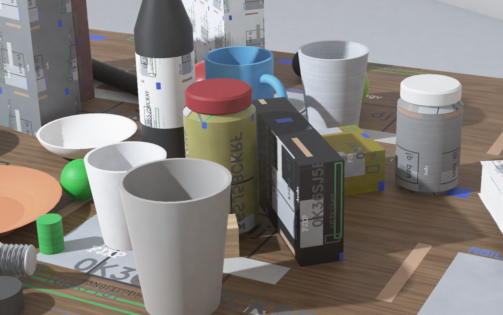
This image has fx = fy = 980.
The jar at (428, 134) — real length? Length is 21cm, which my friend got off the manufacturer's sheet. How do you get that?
Physical size ≈ 21.0 cm (given)
So the length is 21.0 cm.
